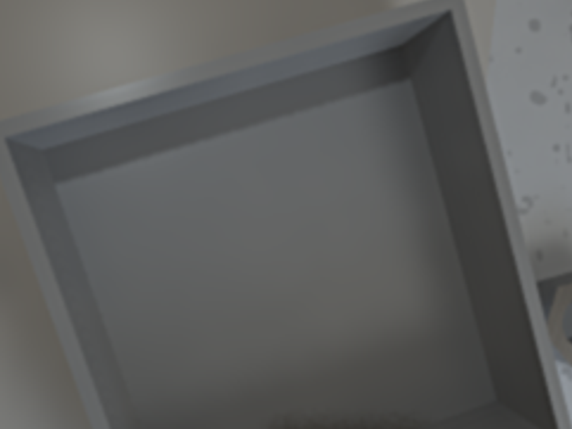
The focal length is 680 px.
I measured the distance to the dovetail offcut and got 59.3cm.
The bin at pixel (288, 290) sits 25.1cm from the camera.
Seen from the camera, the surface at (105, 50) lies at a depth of 24.3cm.
